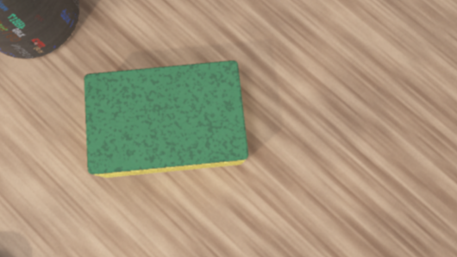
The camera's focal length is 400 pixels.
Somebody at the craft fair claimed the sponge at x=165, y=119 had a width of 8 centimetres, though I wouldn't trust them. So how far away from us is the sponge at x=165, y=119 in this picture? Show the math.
Real span ≈ 6.5 cm
Opposite edges: (159, 67), (168, 170)
Span in the image = √((168 - 159)² + (170 - 67)²) = 103 px
Depth = focal length · real span / span in the image = 400 · 6.5 / 103 = 25.2 cm
